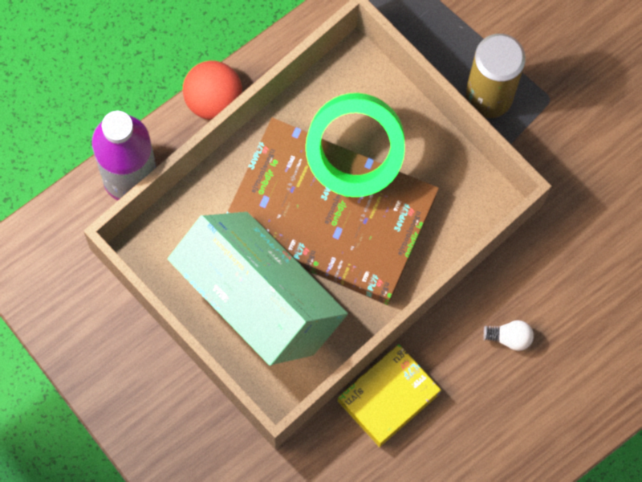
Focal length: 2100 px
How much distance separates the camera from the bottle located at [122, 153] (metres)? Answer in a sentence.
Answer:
The bottle located at [122, 153] sits 2.17 m from the camera.
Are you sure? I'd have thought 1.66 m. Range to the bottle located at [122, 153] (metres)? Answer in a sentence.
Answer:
Measured from the camera, the bottle located at [122, 153] is 2.17 m away.
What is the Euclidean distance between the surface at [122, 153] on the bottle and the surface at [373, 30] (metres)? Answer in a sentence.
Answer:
From the surface at [122, 153] on the bottle to the surface at [373, 30] it is 0.34 m.
